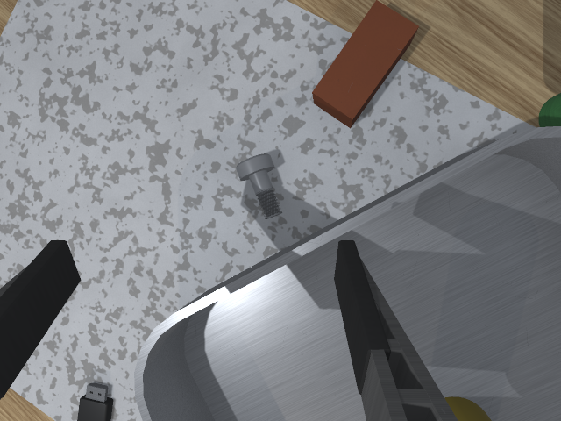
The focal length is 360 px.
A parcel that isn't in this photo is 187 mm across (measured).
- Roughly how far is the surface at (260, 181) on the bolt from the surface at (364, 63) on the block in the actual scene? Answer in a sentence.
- That's roughly 88 mm.
